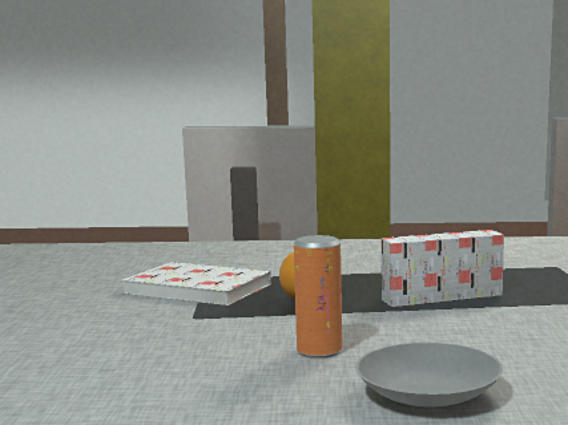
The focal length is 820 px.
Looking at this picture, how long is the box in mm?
176 mm
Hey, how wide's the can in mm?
51 mm
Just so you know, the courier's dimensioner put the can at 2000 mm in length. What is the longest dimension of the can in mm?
2000 mm can't be right. It looks like about 139 mm.
